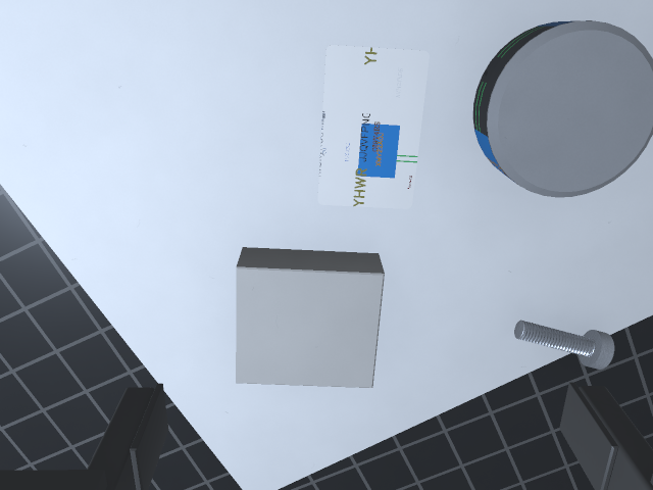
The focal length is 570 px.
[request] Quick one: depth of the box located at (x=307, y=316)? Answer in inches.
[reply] 12.4 in
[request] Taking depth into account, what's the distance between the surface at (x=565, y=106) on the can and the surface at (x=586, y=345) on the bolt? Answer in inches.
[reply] 5.9 in
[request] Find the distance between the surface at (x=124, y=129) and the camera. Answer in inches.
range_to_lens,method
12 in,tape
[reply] 12 in
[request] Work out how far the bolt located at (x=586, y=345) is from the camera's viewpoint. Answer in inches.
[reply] 13.4 in
